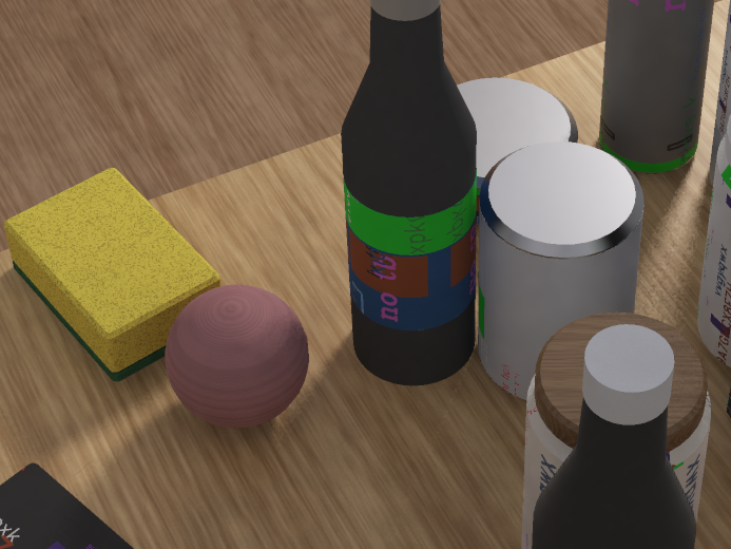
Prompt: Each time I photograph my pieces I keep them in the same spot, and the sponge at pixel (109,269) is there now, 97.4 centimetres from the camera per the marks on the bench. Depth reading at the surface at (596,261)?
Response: about 87.5 centimetres

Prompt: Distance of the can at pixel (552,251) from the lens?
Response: about 87 centimetres

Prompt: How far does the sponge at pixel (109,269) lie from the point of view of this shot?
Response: 97.4 centimetres

